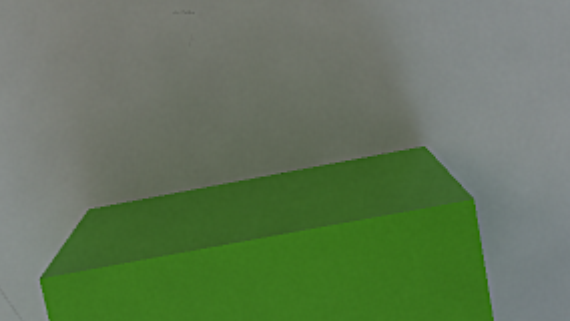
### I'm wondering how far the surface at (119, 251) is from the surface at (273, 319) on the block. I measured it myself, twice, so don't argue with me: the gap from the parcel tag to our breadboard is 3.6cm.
4.2cm

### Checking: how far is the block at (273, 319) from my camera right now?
26.2cm

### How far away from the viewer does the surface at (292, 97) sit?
33.1cm

